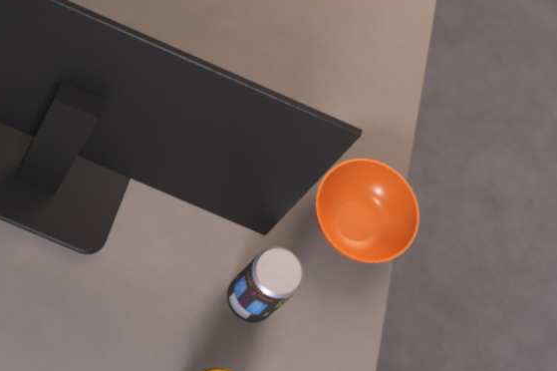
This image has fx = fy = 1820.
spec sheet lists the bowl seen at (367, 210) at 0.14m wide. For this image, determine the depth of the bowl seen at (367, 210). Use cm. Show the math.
Physical size = 14.0 cm (as stated)
Opposite edges: (315, 210), (417, 210)
Size in pixels = 417 - 315 = 102 px
Distance from the camera = focal length * physical size / size in pixels = 1820 * 14.0 / 102 = 249.8 cm
